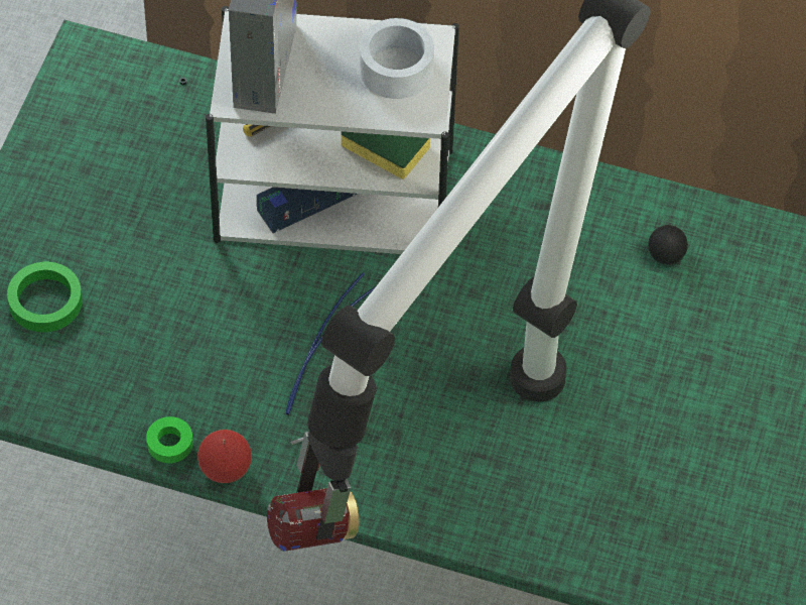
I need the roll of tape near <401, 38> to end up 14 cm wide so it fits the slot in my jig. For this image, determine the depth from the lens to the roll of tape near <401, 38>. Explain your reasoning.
True span ≈ 10.0 cm
Opposite edges: (360, 58), (433, 58)
Apparent span = 433 - 360 = 73 px
Focal length ≈ 3020 px
Distance from the camera = focal length × true span / apparent span = 3020 × 10.0 / 73 = 413.7 cm
